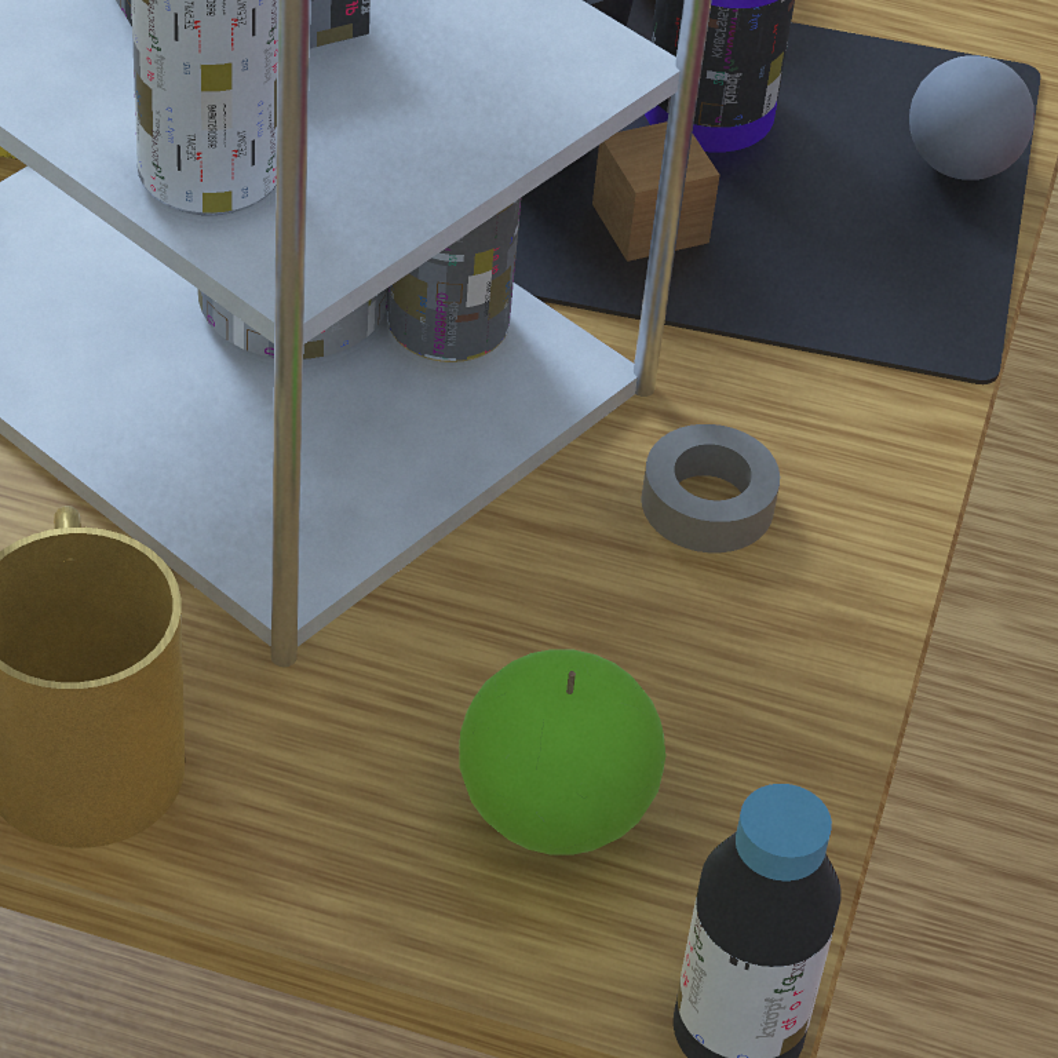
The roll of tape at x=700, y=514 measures 5 cm across.
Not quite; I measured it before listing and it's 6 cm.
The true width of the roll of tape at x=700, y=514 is 6 cm.
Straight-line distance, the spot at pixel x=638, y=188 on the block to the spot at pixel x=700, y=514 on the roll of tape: 19 cm.
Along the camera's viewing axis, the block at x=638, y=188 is 142 cm out.
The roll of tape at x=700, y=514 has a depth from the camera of 131 cm.
